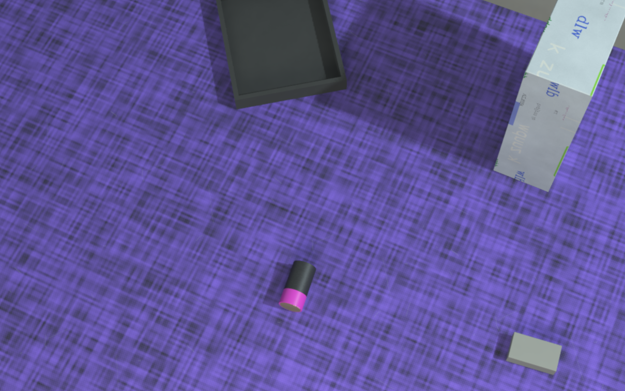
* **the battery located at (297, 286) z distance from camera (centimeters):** 103.6
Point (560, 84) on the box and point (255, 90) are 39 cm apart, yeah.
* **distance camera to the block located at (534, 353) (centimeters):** 100.1
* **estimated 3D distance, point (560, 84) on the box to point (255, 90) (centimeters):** 39
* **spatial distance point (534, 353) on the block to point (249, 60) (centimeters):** 47.7
